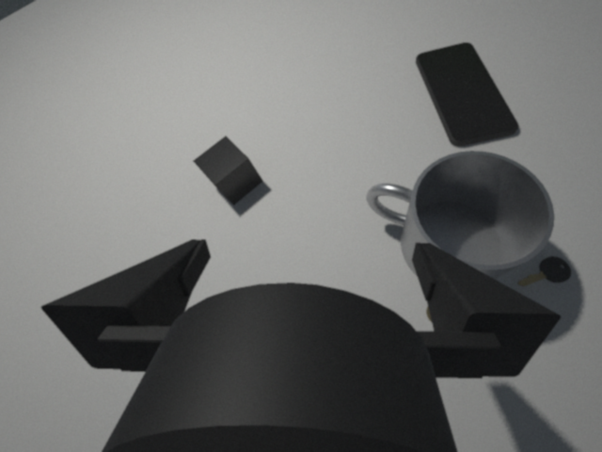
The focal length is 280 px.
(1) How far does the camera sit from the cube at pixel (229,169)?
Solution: 29 centimeters.
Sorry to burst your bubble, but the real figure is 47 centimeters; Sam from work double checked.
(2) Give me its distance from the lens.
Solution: 47 centimeters.
